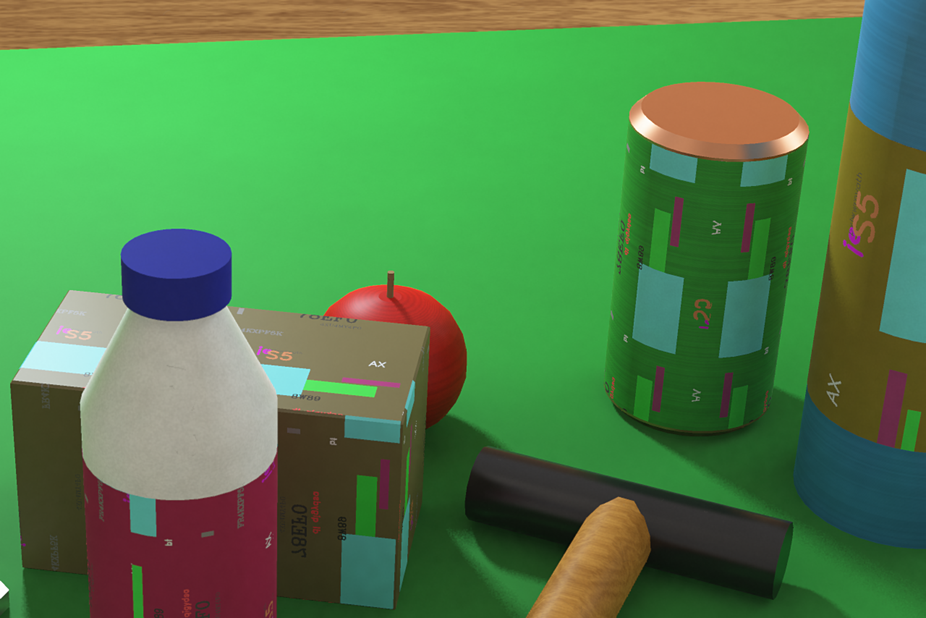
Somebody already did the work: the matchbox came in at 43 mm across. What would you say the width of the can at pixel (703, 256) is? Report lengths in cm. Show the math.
Depth ~ 75.4 cm
Edges: (615, 250), (789, 267)
Span in the image = sqrt((789 - 615)**2 + (267 - 250)**2) = 175 px
Focal length ~ 2020 px
True span = depth * span in the image / focal length = 75.4 * 175 / 2020 = 6.5 cm
